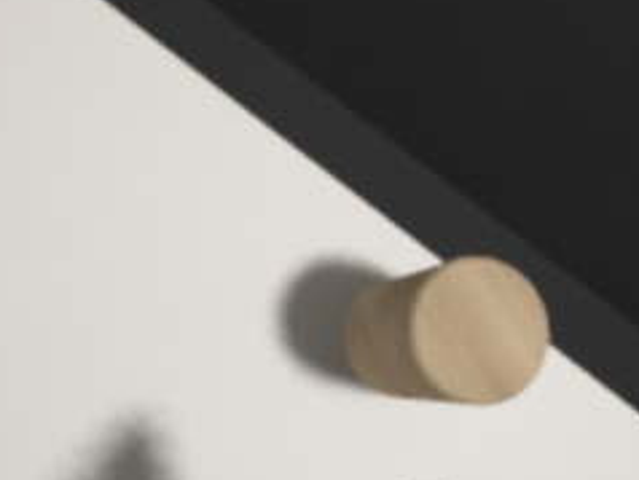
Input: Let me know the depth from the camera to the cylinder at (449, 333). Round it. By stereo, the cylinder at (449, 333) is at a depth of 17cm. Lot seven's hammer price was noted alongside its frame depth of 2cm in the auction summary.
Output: 17cm
